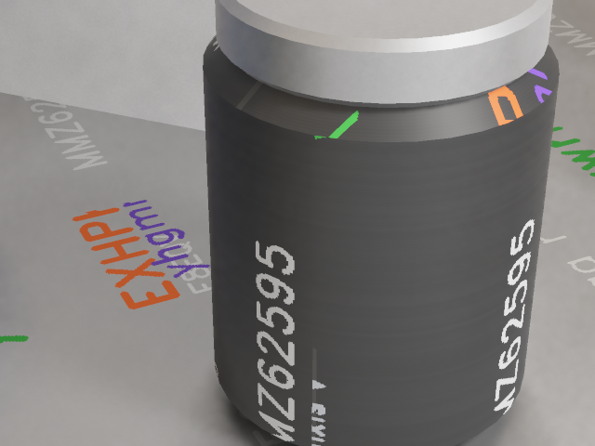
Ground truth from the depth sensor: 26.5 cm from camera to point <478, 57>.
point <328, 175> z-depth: 27.3 cm
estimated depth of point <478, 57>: 26.5 cm
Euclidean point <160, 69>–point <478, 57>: 21.3 cm
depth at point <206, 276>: 38.8 cm
